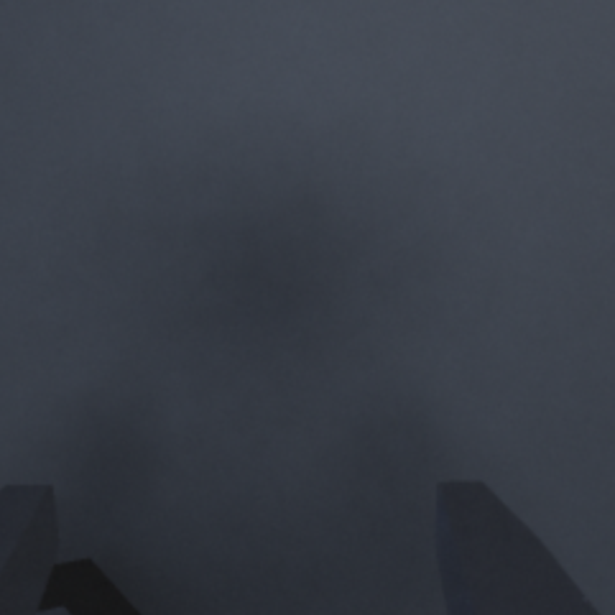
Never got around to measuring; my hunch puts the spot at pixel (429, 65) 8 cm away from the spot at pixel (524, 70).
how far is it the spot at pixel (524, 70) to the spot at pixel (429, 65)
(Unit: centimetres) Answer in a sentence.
The direct distance between the spot at pixel (524, 70) and the spot at pixel (429, 65) works out to 2.3 cm.
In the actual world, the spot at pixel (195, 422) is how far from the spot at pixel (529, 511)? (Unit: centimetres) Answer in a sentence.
Measured point to point, the spot at pixel (195, 422) and the spot at pixel (529, 511) are 8.4 cm apart.
